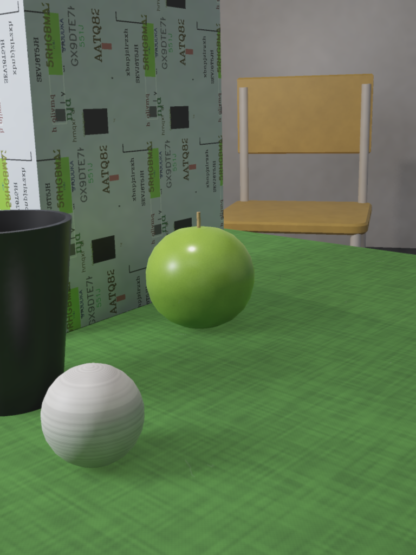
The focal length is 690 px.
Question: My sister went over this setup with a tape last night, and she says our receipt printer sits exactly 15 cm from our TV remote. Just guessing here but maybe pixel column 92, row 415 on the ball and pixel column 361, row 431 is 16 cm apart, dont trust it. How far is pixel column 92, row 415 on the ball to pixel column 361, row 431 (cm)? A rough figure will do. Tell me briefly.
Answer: About 12 cm apart.

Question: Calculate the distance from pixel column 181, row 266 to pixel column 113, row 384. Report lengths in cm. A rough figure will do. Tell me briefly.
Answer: 16 cm or so.

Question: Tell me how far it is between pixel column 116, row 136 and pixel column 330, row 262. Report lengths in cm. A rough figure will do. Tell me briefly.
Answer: 26 cm or so.

